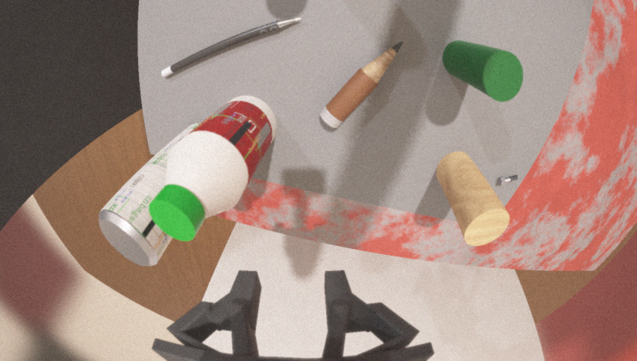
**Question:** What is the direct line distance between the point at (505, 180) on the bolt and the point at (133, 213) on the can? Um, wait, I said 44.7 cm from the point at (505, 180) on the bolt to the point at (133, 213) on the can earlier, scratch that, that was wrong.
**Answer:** around 32.3 cm

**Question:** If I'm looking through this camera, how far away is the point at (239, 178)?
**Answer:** around 13.3 cm

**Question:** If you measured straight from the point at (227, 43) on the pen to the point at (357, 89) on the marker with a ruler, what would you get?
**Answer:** around 10.8 cm

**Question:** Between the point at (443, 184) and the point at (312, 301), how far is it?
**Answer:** around 45.9 cm

